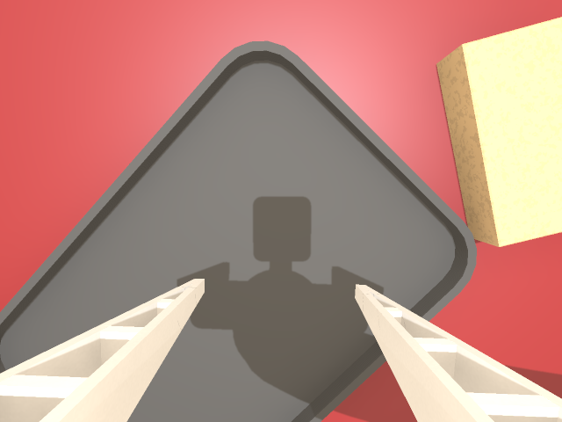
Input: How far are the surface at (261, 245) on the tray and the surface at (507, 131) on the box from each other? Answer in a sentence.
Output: That's roughly 15.9 cm.
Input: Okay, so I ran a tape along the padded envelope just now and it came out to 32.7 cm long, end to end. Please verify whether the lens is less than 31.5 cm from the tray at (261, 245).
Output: yes
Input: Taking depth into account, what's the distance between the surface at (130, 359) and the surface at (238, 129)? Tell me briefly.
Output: Around 15.1 cm, point to point.
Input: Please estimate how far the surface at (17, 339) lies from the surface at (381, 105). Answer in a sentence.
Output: The distance is about 30.2 cm.
